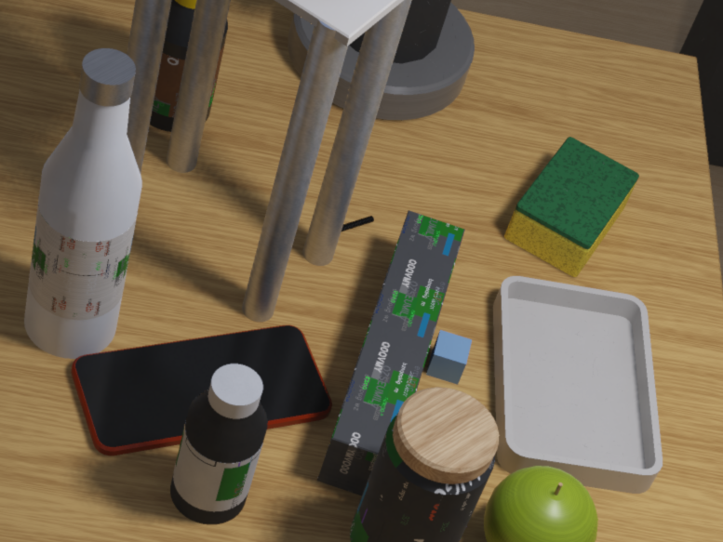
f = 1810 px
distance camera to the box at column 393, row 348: 1.175 meters.
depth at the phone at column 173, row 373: 1.173 meters.
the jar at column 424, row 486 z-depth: 1.032 meters.
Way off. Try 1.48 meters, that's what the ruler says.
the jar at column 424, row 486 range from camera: 1.48 meters.
